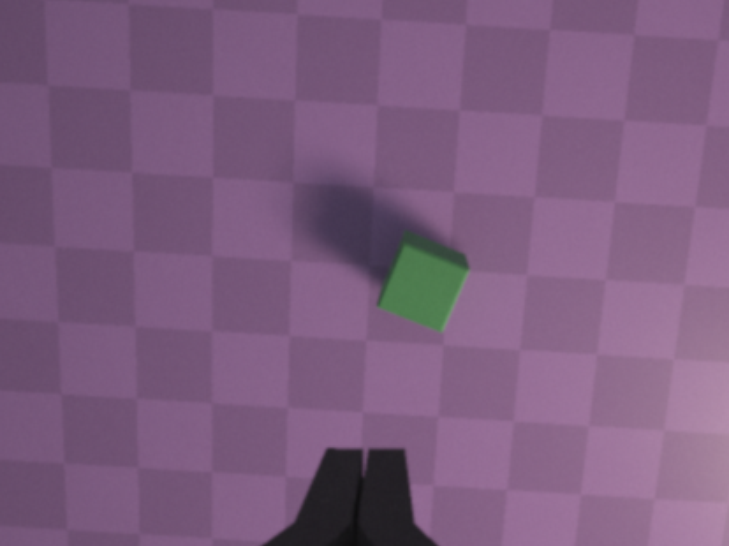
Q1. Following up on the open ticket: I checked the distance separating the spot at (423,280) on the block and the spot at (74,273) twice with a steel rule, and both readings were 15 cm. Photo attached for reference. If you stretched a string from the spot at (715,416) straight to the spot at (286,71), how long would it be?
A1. It comes to 23.4 cm.

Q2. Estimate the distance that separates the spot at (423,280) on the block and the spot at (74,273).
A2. 15 cm

